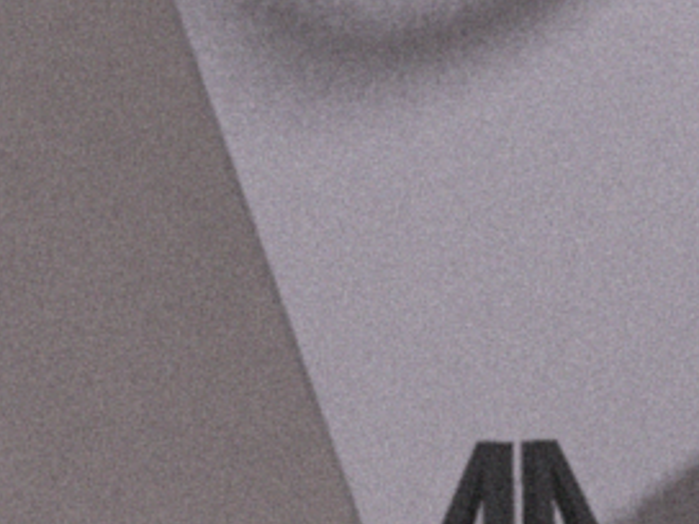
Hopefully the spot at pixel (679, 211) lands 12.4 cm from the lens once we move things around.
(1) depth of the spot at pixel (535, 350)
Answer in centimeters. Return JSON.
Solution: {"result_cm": 16}
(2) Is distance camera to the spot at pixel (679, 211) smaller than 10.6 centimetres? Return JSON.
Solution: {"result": false}
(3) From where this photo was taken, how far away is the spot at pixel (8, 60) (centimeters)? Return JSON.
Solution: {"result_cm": 97.9}
